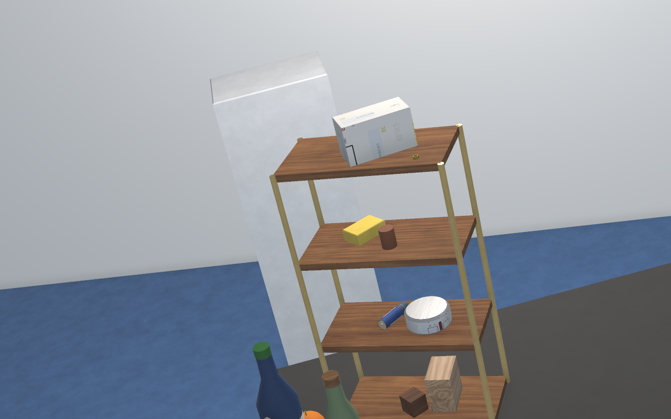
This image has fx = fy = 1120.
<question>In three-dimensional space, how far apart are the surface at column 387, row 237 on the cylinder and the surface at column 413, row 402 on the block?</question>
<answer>0.4 m</answer>
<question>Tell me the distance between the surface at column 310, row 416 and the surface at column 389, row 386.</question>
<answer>0.2 m</answer>
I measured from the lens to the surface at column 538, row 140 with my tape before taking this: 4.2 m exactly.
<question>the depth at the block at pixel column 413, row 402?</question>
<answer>2.1 m</answer>
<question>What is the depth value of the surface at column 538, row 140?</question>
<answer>4.2 m</answer>
